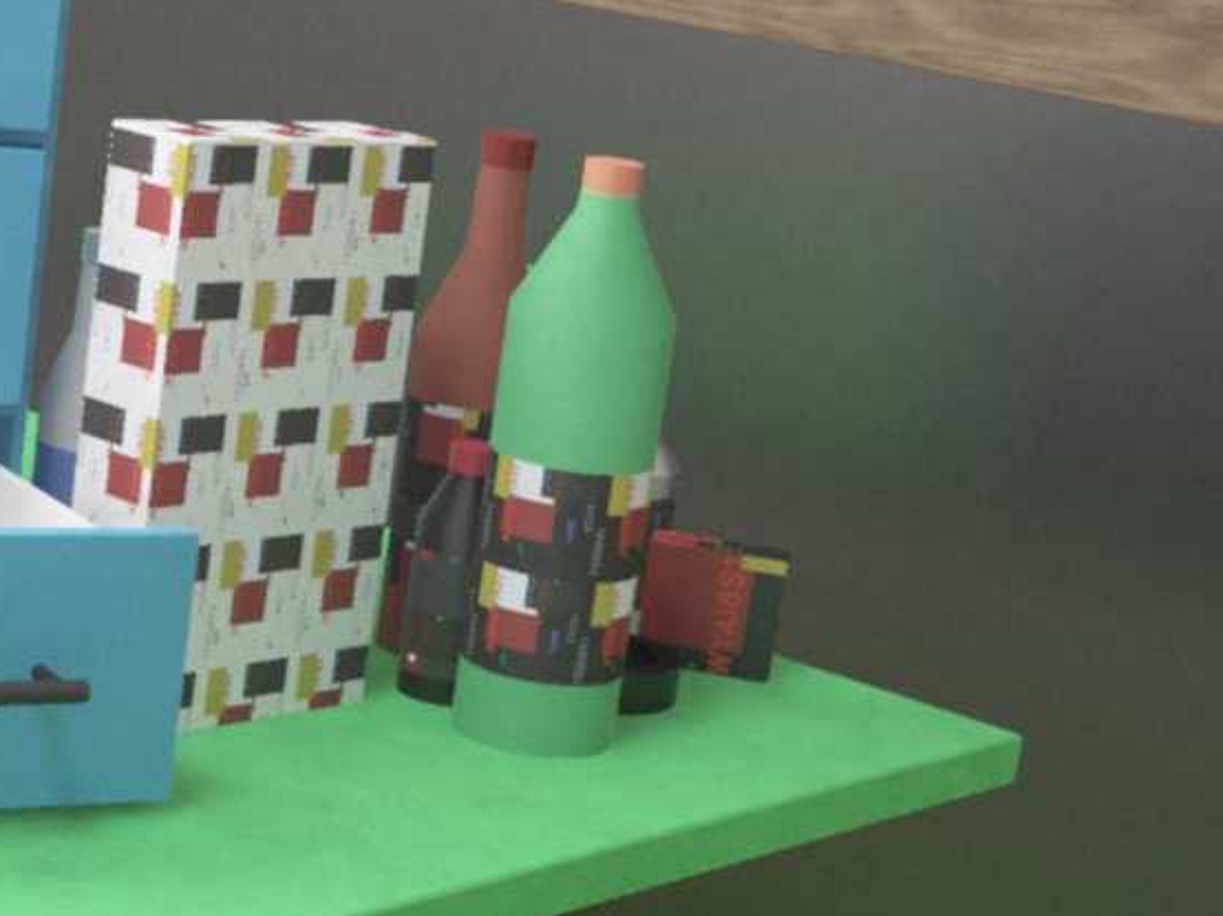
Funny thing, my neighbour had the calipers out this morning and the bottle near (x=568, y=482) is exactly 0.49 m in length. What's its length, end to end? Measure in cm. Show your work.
Real size ≈ 49.0 cm, as given
No estimate is needed, so the answer is 49.0 cm.
